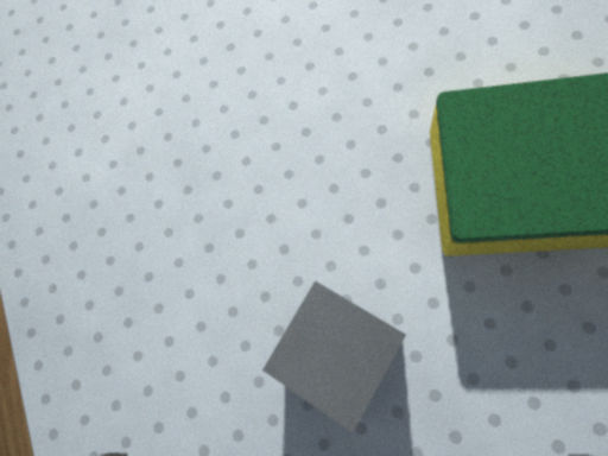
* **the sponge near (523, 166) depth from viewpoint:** 16.4 cm
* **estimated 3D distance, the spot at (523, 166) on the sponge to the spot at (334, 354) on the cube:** 10 cm
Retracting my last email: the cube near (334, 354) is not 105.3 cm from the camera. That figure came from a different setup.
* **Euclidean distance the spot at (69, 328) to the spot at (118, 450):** 6.5 cm
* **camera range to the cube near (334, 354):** 15.6 cm
